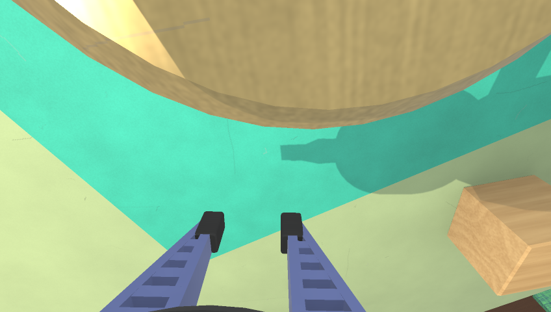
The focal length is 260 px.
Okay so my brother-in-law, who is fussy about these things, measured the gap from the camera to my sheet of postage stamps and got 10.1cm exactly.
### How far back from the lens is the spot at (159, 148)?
15.9cm

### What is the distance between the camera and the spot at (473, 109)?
17cm

